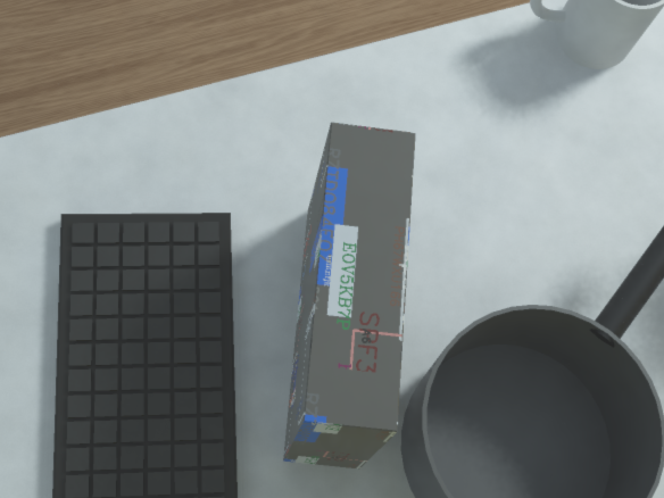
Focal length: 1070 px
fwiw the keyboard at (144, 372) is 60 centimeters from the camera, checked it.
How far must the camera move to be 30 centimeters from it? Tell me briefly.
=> It works out to 30 centimeters.
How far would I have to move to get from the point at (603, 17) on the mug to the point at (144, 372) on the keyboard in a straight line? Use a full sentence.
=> A string stretched from the point at (603, 17) on the mug to the point at (144, 372) on the keyboard would measure 35.2 centimeters.
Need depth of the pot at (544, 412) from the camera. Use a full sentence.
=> Relative to the camera, the pot at (544, 412) sits at a depth of 62.7 centimeters.
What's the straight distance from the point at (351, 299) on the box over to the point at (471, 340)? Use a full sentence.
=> The distance from the point at (351, 299) on the box to the point at (471, 340) is 12.5 centimeters.
